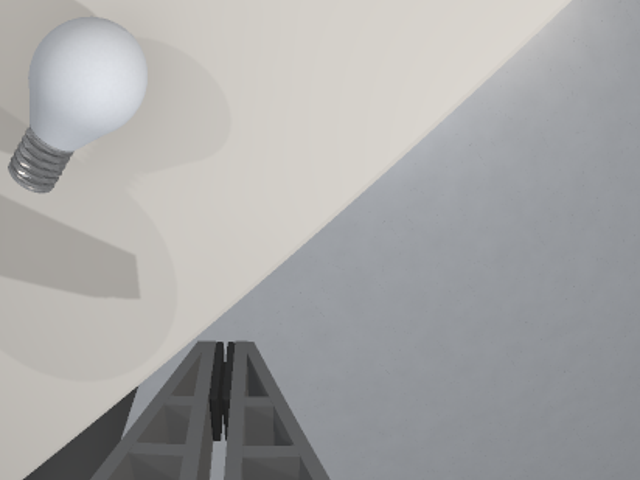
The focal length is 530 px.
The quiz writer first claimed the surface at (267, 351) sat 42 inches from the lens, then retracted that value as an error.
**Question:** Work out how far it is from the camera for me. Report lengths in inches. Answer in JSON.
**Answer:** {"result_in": 46.9}

